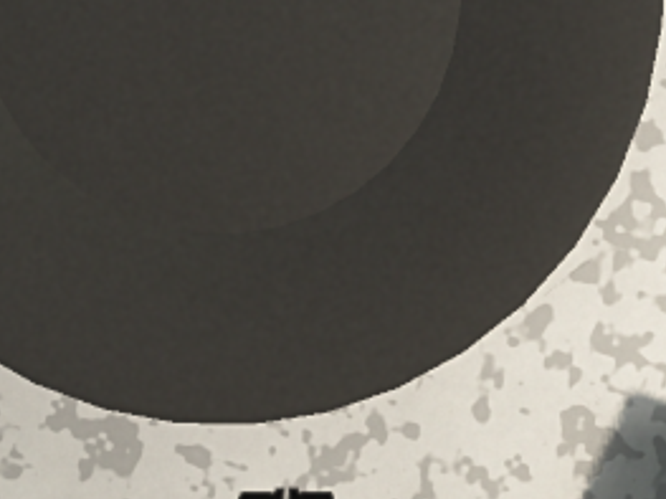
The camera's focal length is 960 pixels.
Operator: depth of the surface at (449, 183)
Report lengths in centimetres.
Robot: 26.2 cm
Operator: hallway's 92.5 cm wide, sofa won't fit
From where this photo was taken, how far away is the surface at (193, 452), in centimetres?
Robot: 29.4 cm
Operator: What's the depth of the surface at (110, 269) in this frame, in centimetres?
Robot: 27.3 cm
